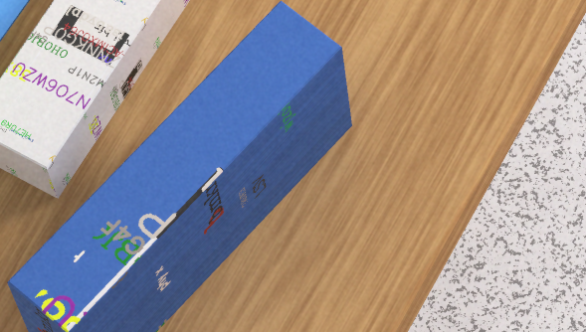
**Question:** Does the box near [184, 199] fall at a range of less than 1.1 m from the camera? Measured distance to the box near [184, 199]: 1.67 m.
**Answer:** no

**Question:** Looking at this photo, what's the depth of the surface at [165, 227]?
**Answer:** approximately 1.66 m

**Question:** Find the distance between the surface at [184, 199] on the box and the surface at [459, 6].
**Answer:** approximately 0.26 m

